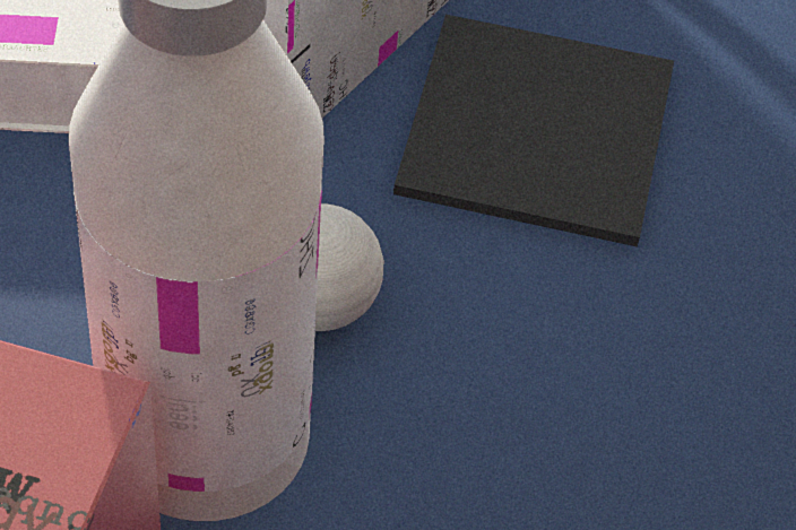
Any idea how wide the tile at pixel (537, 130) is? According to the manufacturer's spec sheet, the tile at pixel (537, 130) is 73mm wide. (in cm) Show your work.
Real size ≈ 7.3 cm, as given
Answer: 7.3 cm
